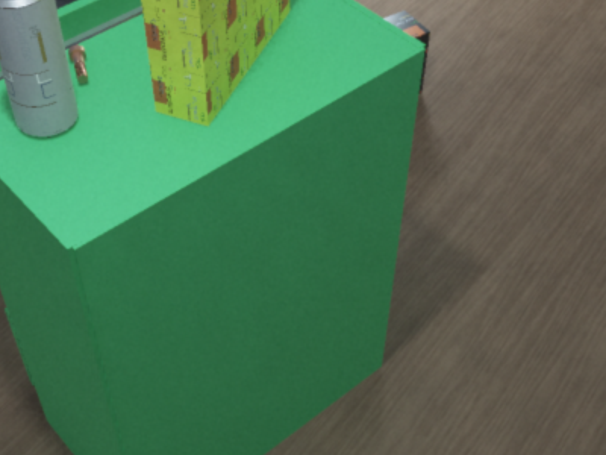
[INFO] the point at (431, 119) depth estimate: 159.3 centimetres.
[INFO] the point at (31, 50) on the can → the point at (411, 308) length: 74 centimetres.
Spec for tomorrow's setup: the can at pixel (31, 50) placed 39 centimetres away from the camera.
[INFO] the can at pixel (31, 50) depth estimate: 72.1 centimetres.
